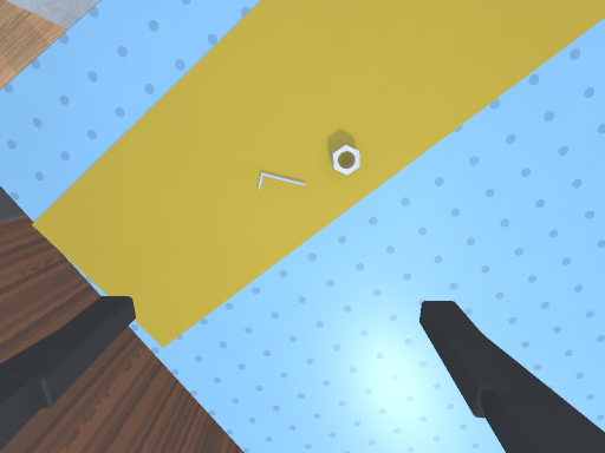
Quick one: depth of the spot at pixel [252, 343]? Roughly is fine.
Along the camera's viewing axis, the spot at pixel [252, 343] is 37 centimeters out.
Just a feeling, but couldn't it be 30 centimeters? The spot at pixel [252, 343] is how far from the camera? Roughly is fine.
The range from the camera to the spot at pixel [252, 343] is 37 centimeters.
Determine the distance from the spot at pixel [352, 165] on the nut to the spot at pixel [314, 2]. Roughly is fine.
The spot at pixel [352, 165] on the nut and the spot at pixel [314, 2] are 15 centimeters apart.
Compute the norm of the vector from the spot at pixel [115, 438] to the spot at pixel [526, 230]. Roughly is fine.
Measured point to point, the spot at pixel [115, 438] and the spot at pixel [526, 230] are 71 centimeters apart.
